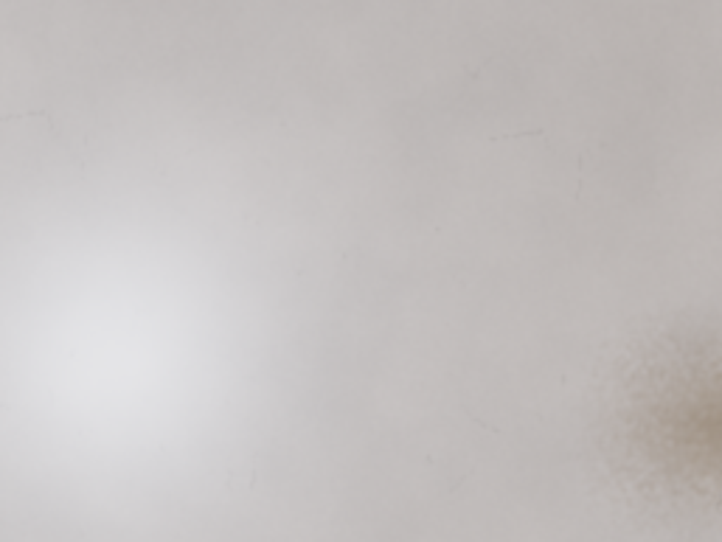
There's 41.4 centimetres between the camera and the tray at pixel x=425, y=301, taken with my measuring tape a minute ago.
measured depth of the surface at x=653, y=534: 41.4 centimetres
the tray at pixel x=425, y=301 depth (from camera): 41.4 centimetres
